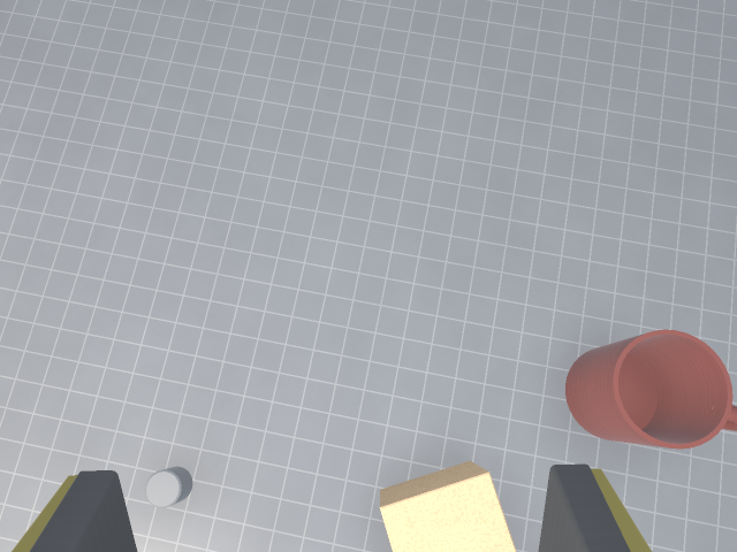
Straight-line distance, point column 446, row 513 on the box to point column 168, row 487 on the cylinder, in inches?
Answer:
7.8
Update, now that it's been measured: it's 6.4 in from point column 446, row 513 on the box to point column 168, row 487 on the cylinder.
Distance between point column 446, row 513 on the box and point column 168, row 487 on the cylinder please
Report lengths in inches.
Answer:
6.4
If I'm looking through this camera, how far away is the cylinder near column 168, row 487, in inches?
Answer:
13.4
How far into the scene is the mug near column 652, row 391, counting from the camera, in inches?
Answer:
14.3
